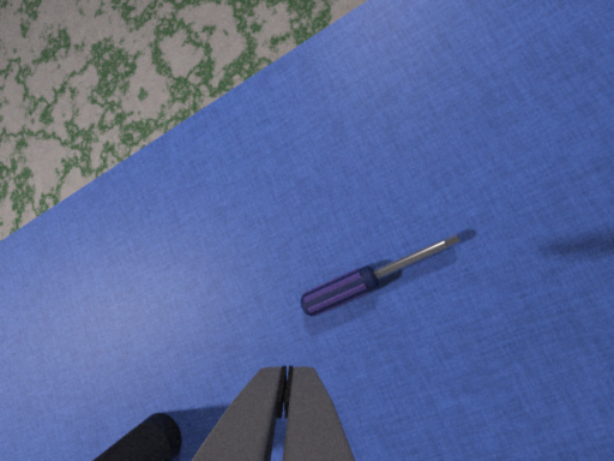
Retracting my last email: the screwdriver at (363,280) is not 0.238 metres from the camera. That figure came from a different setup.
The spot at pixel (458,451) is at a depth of 0.197 metres.
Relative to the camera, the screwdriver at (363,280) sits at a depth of 0.198 metres.
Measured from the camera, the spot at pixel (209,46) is 1.326 metres away.
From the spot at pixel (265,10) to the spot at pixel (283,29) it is 0.141 metres.
